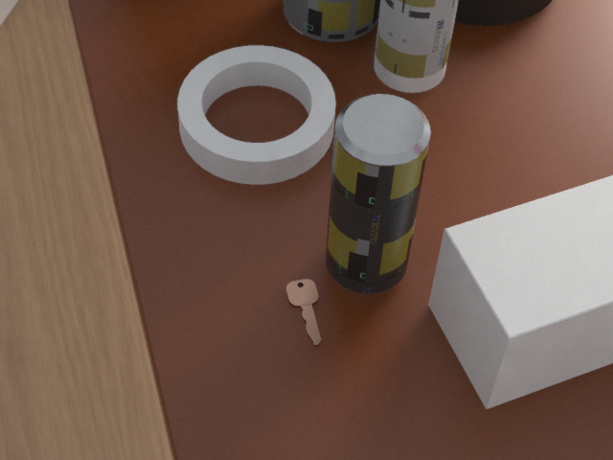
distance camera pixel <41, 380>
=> Pixel <41, 380> sits about 67.9 inches away.
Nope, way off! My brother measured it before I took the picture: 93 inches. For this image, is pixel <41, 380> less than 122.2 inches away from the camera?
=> Yes
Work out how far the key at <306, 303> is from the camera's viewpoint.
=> The depth is 38.9 inches.
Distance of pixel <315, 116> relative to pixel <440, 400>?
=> It comes to 11.8 inches.
